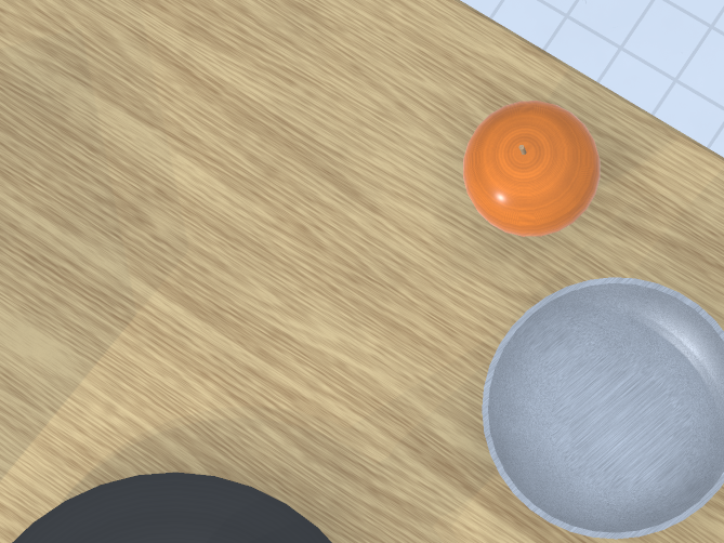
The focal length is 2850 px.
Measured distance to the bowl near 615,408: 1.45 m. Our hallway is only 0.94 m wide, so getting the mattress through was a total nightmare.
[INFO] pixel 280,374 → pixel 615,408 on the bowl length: 0.18 m
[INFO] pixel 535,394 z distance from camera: 1.45 m
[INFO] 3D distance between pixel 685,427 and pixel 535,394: 0.08 m
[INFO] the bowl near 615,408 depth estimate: 1.45 m
